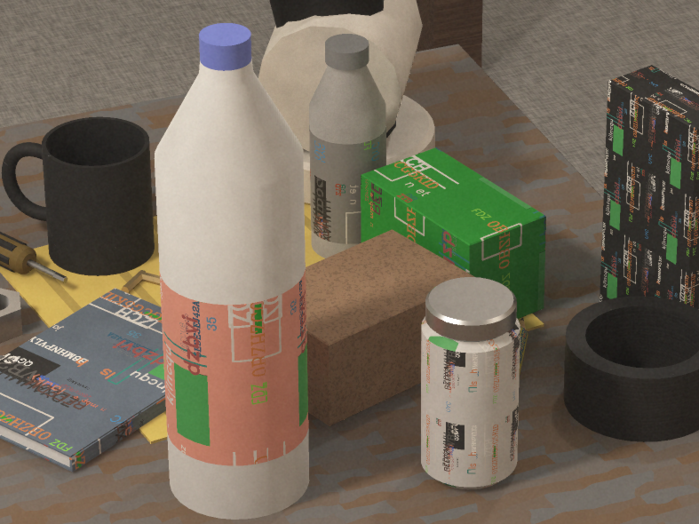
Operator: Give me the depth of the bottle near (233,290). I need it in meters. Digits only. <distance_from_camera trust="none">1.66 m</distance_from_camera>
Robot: 1.85
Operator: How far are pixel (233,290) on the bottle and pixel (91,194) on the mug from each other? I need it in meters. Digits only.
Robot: 0.33
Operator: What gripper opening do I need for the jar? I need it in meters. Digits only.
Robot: 0.06
